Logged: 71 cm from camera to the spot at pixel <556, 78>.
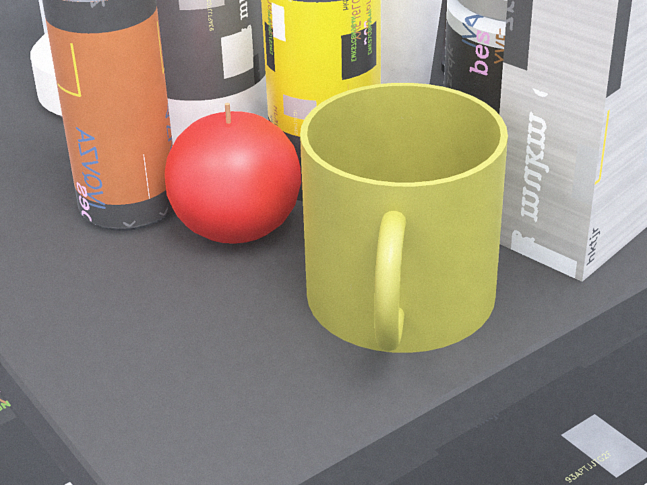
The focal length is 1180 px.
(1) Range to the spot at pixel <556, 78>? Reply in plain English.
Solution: The stated value is 71 cm.
